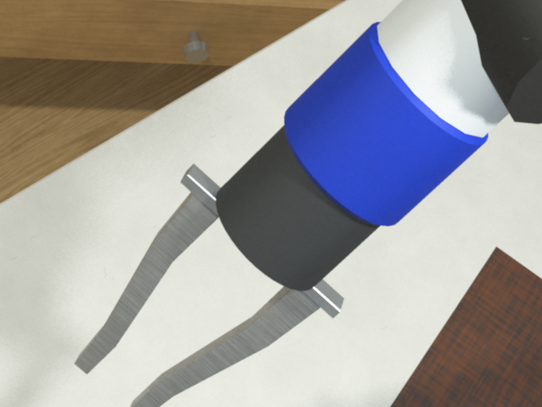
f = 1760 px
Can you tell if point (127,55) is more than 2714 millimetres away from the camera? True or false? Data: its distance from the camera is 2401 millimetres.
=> false
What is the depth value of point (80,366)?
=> 1164 millimetres
